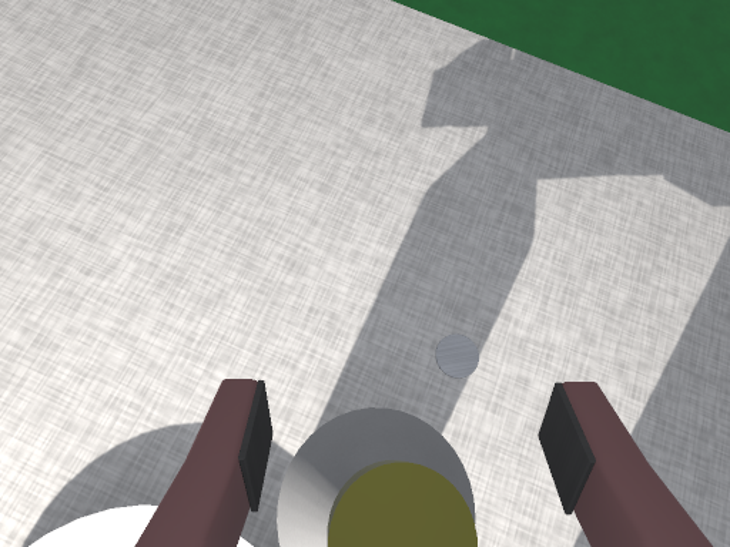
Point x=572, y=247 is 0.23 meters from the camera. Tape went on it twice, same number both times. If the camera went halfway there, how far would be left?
0.115 meters

